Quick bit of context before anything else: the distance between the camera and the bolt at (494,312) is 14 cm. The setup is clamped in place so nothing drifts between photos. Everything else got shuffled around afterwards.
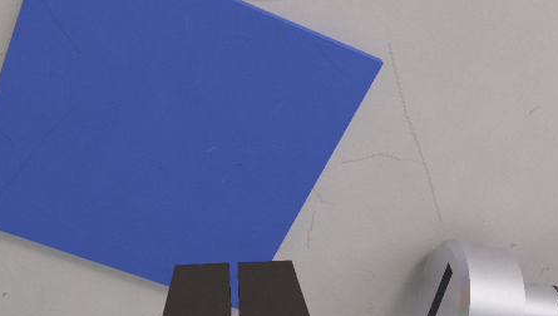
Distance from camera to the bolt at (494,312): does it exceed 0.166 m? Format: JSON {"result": false}
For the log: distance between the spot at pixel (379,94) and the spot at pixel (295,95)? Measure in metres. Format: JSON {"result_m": 0.016}
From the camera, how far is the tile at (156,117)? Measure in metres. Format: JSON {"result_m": 0.139}
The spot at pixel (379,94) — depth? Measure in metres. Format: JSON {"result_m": 0.142}
